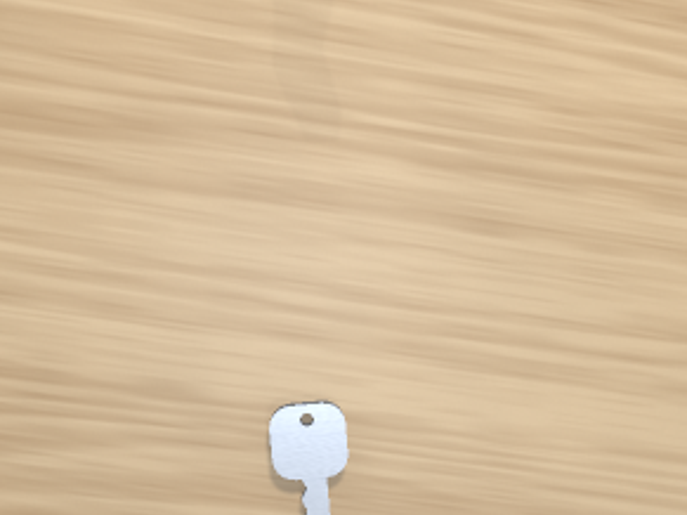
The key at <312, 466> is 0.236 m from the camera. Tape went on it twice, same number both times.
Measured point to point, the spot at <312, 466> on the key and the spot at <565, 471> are 0.078 m apart.
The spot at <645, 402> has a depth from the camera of 0.244 m.
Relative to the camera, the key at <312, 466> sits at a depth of 0.236 m.
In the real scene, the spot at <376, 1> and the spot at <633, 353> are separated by 0.13 m, point to point.
